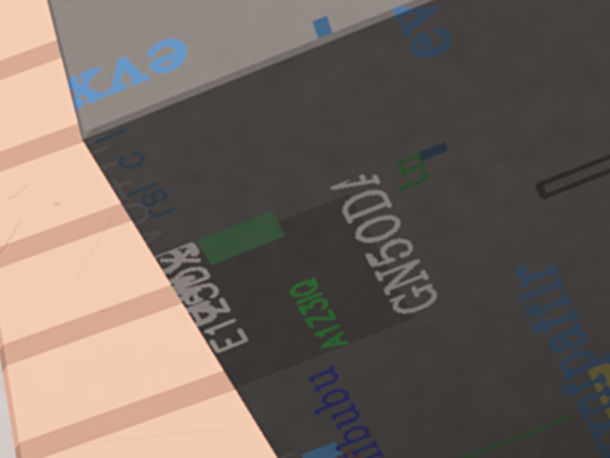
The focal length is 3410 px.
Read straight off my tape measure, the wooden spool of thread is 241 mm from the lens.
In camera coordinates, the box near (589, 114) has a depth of 592 mm.
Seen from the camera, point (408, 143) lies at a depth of 587 mm.
